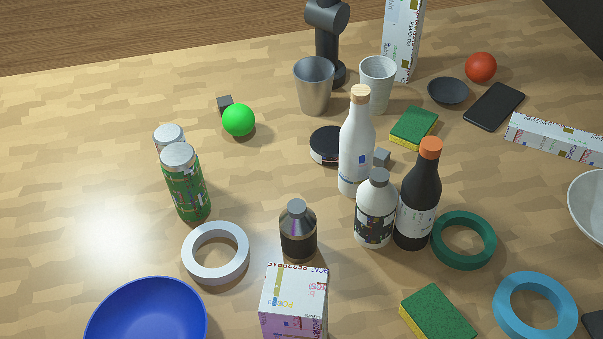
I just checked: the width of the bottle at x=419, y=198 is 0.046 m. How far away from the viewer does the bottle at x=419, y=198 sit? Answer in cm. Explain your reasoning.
Real size = 4.6 cm (from the question)
Endpoints: (401, 188), (439, 198)
Apparent size = √((439 − 401)² + (198 − 188)²) = 39 px
Focal length ≈ 510 px
Depth = focal length × real size ÷ apparent size = 510 × 4.6 ÷ 39 = 60.2 cm
